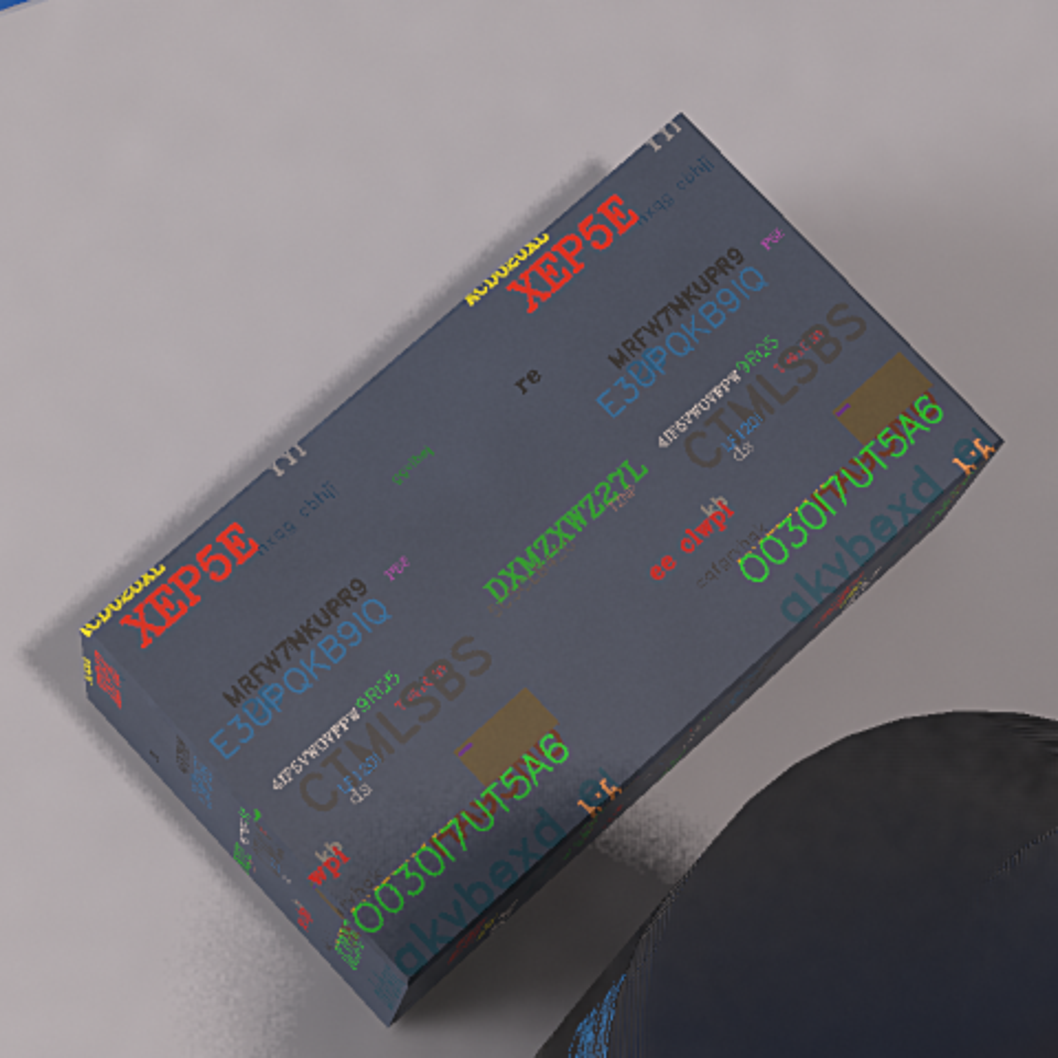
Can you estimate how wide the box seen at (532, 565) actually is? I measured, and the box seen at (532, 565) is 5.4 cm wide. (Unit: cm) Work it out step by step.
Real size ≈ 5.4 cm (from the question)
Answer: 5.4 cm
